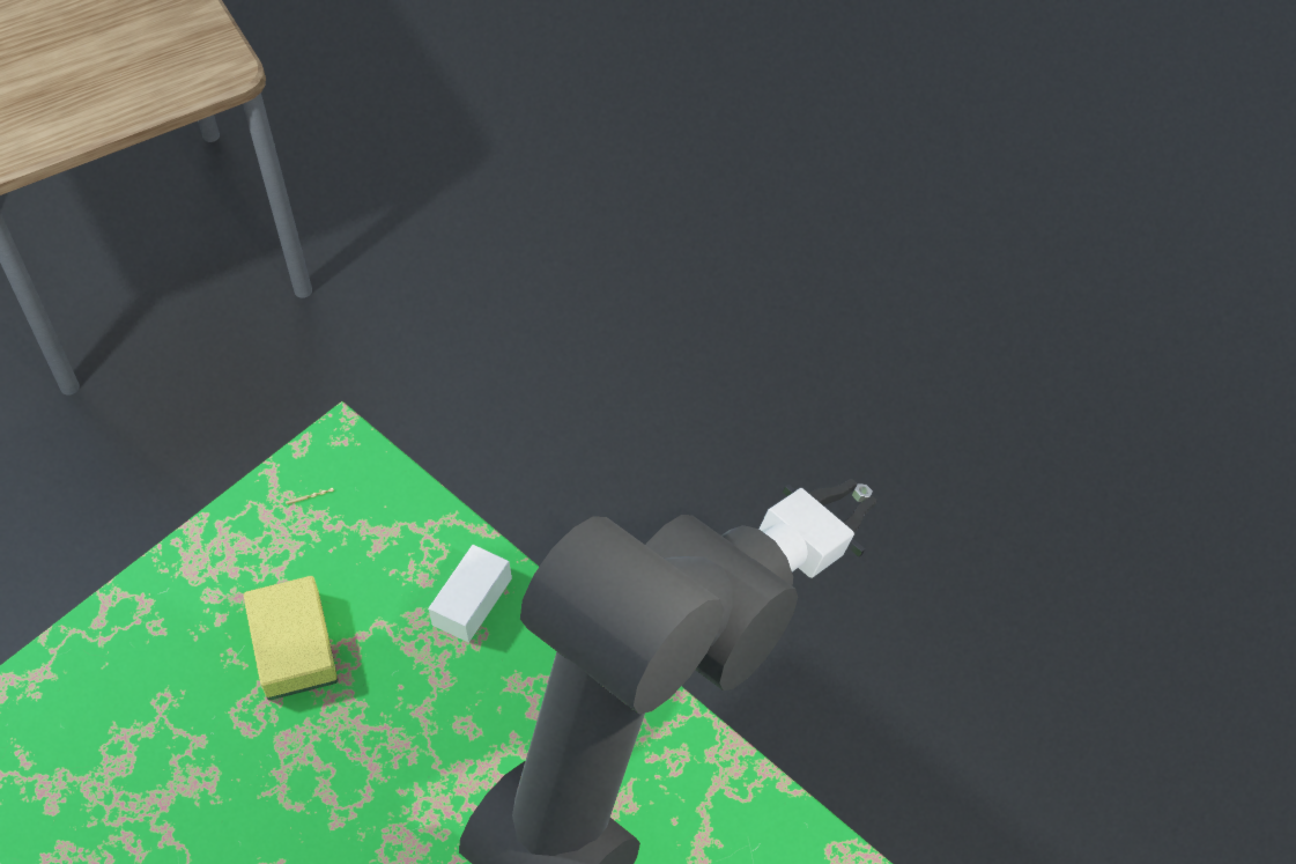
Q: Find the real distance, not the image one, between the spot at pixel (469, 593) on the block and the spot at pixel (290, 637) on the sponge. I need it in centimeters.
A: 18 cm
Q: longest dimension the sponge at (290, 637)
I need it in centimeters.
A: 12 cm
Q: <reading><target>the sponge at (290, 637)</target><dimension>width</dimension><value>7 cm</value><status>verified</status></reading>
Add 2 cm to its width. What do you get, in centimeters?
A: 9 cm
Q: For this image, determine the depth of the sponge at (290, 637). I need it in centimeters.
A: 181 cm
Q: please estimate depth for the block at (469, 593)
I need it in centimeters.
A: 184 cm
